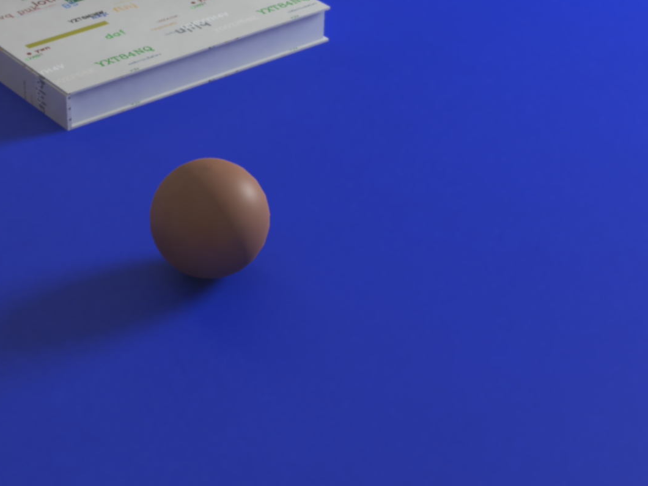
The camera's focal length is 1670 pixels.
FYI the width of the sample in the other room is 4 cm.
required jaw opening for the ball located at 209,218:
4 cm
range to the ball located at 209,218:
57 cm
